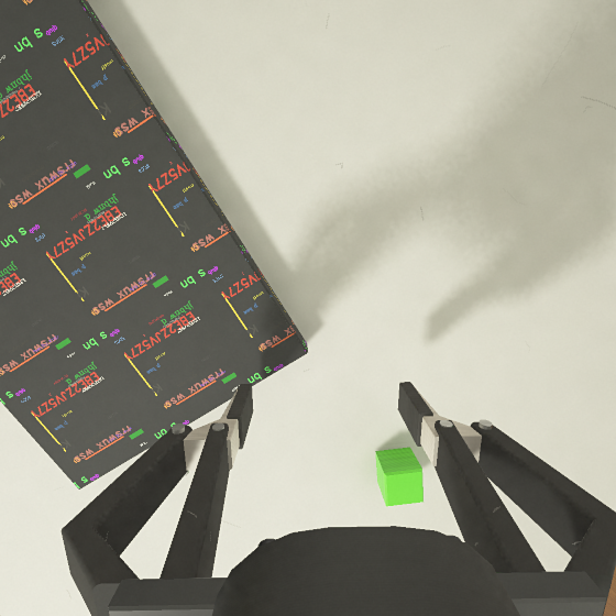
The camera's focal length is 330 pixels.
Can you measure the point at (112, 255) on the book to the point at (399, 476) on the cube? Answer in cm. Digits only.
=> 19.6
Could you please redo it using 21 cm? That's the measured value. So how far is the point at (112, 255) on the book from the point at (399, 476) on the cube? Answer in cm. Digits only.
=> 21
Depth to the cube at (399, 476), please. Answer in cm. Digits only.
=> 20.2
